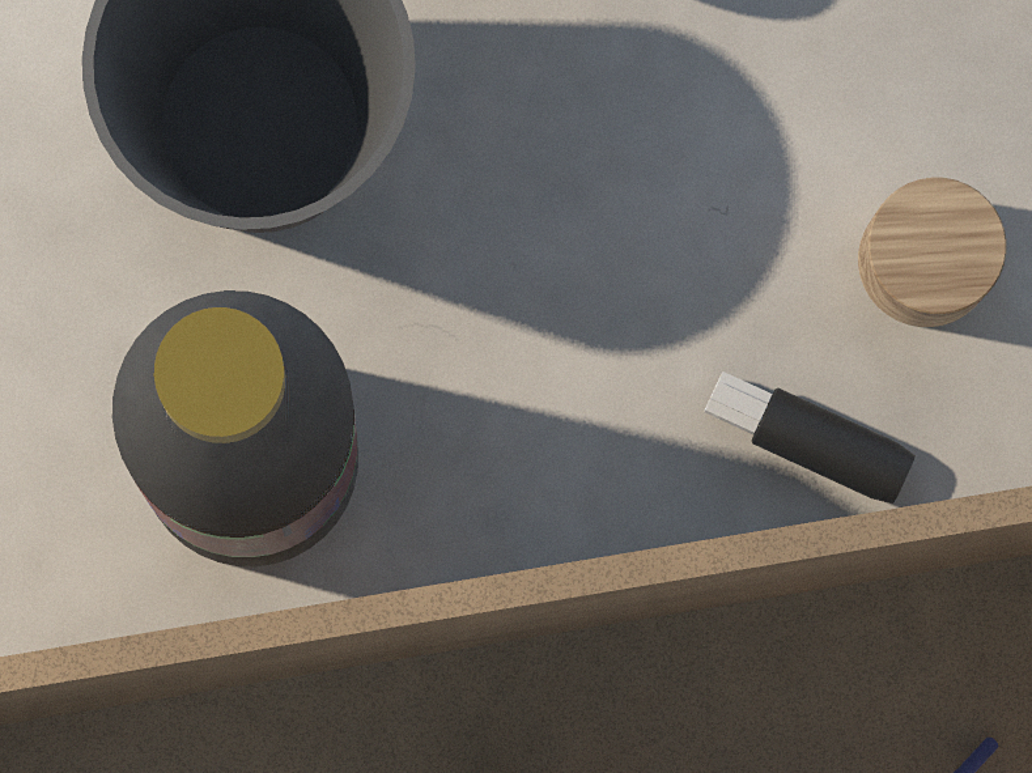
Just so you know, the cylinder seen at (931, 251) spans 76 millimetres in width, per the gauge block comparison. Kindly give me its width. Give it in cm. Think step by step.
Actual size = 7.6 cm (from the question)
No estimate is needed, so the answer is 7.6 cm.
